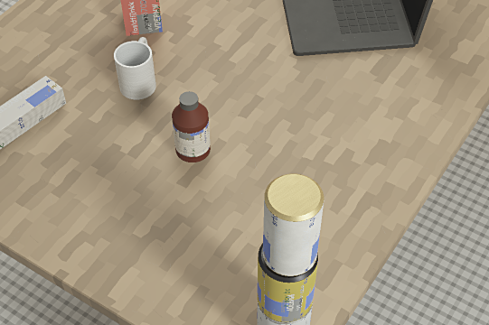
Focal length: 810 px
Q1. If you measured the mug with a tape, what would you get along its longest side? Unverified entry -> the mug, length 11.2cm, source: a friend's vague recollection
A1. 10cm.

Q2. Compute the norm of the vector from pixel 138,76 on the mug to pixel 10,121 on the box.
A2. 22.9cm.

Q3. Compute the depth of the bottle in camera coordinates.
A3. 129.2cm.

